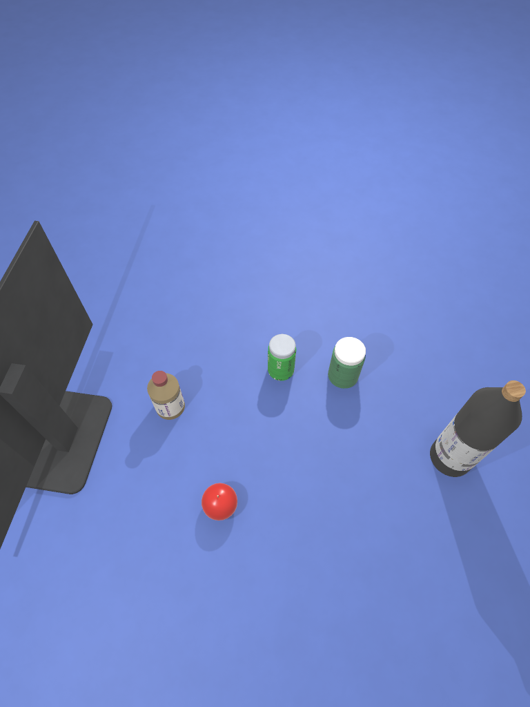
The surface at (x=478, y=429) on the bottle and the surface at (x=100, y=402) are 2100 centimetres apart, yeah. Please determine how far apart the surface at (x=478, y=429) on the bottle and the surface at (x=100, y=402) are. That 2100 centimetres doesn't fit this picture. I'd estimate 77.3 centimetres.
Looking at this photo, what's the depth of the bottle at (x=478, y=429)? 82.4 centimetres
